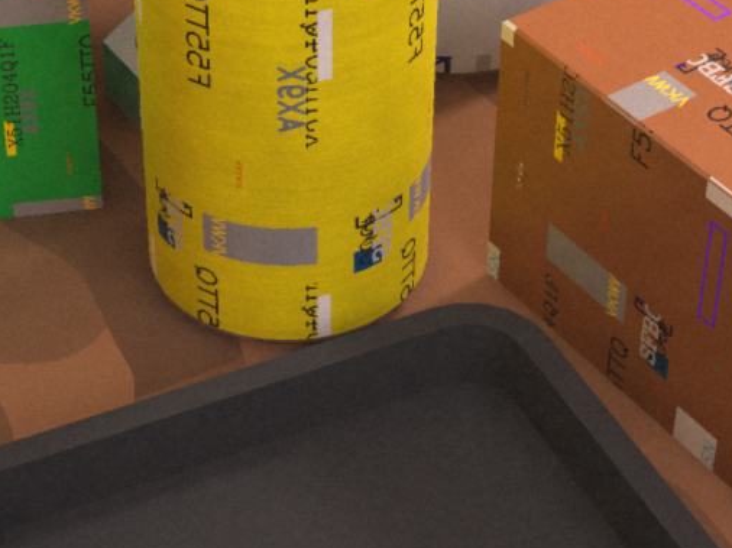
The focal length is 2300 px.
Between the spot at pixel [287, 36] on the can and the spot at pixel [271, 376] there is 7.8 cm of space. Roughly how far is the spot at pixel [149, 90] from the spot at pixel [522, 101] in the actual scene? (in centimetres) 8.6
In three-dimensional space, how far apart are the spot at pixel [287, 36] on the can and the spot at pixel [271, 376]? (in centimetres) 7.8
